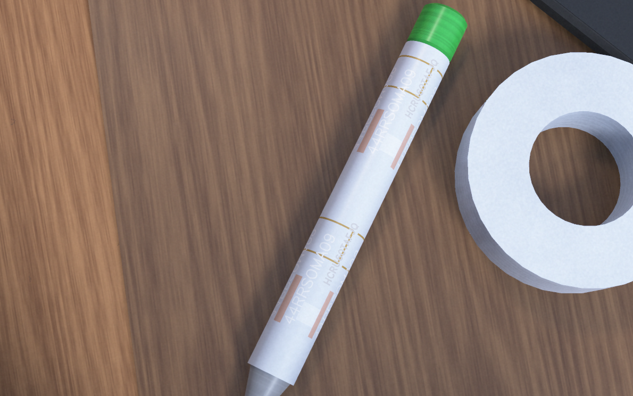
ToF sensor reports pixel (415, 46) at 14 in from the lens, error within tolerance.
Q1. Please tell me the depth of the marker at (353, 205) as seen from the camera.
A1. Around 13.5 in

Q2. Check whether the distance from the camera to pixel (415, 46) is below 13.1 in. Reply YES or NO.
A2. NO

